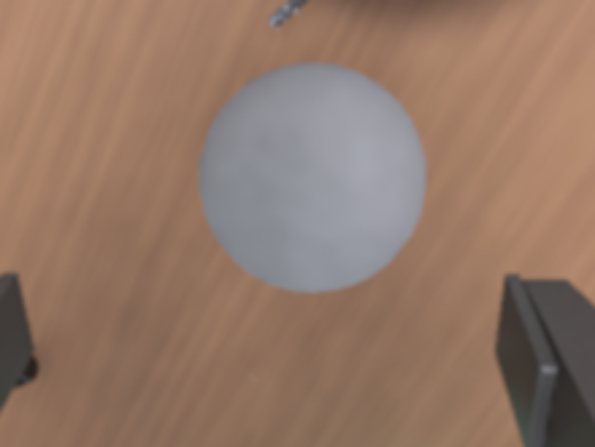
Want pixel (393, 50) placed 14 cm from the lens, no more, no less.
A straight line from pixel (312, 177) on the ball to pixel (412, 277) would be 9 cm long.
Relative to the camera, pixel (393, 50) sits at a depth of 18 cm.
